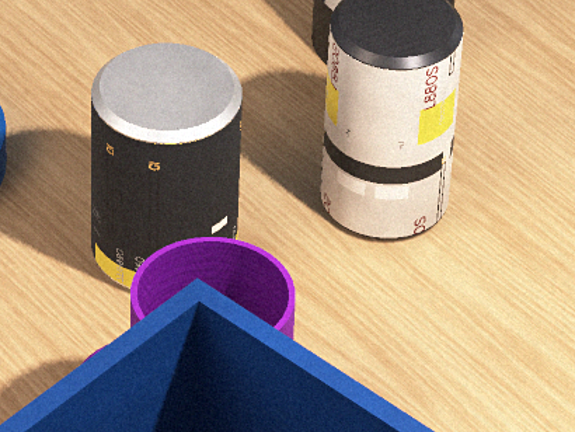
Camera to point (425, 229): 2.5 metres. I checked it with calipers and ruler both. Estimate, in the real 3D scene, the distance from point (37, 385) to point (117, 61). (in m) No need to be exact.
0.2 metres.
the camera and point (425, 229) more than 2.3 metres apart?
Yes.
